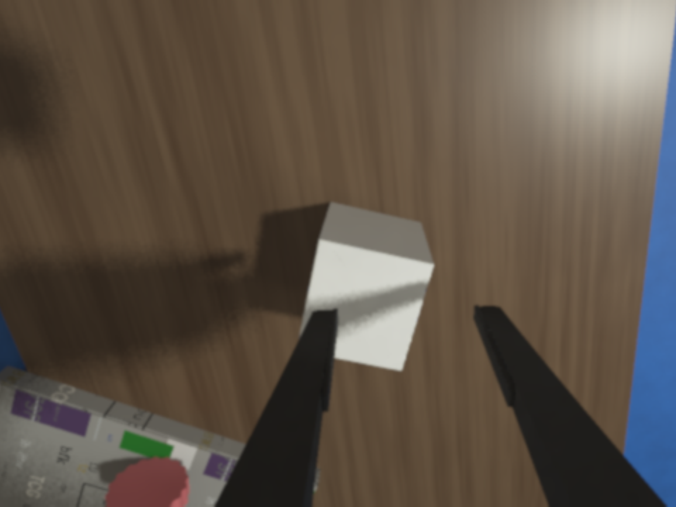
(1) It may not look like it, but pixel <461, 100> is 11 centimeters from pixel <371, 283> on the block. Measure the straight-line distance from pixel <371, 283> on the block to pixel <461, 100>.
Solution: 11 centimeters.
